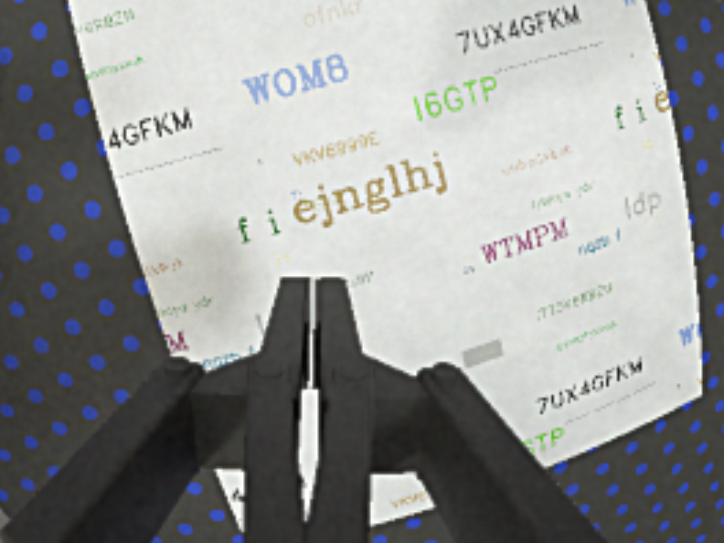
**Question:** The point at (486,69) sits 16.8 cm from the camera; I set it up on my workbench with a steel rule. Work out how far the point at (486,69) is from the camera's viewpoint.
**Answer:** 16.8 cm

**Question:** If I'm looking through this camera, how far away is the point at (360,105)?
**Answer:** approximately 16.6 cm

